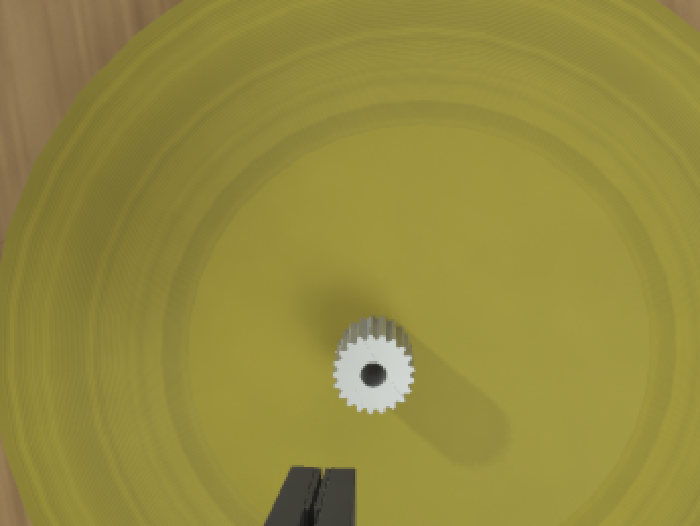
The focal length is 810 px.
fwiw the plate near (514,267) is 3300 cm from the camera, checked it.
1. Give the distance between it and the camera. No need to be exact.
That 3300 cm doesn't fit this picture. I'd estimate 25 cm.
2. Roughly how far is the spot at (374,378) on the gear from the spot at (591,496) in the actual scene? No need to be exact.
About 8 cm, straight-line.
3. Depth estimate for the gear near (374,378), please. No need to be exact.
I'd estimate 24 cm.
